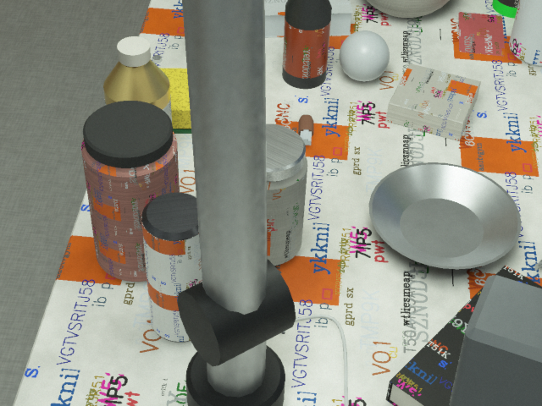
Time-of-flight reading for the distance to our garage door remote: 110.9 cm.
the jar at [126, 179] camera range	78.8 cm
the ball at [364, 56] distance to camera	106.8 cm
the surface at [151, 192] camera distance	80.6 cm
